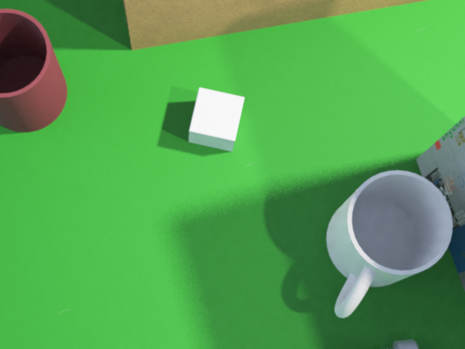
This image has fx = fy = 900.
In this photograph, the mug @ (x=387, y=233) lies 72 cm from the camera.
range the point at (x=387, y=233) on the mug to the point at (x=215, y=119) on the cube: 17 cm
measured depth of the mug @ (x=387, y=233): 72 cm
